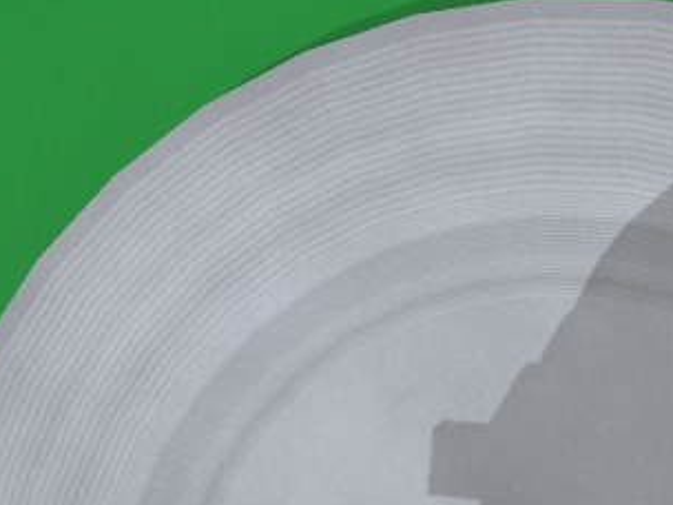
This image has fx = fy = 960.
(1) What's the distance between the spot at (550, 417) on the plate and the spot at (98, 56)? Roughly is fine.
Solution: 10 cm
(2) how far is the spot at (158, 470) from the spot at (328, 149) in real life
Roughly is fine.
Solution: 6 cm
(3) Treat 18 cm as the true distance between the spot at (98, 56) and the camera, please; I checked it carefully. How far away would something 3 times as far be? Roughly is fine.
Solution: 54 cm
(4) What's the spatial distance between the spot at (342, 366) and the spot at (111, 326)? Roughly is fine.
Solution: 4 cm
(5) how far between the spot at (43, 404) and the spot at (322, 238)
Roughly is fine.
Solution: 5 cm
